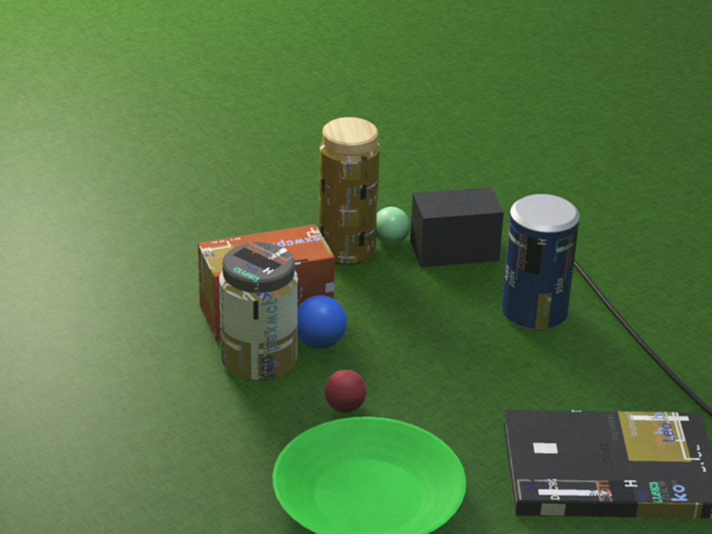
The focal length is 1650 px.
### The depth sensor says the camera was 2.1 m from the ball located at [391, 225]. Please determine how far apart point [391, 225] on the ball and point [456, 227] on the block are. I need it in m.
0.09

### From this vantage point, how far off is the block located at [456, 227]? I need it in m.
2.07

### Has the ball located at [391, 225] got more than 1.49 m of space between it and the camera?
Yep

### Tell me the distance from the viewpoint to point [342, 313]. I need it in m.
1.92

